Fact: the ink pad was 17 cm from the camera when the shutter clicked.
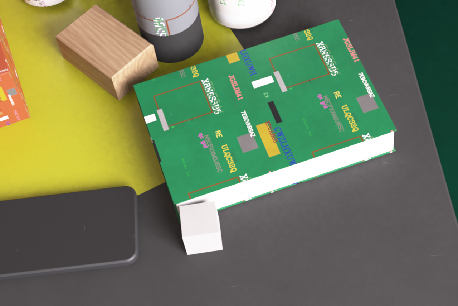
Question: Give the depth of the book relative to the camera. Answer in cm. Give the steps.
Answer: Real size: about 20.0 cm
Endpoints: (156, 154), (371, 82)
Apparent size = sqrt((371 - 156)^2 + (154 - 82)^2) = 227 px
Focal length: about 1000 px
Distance from the camera = focal length * real size / apparent size = 1000 * 20.0 / 227 = 88.1 cm
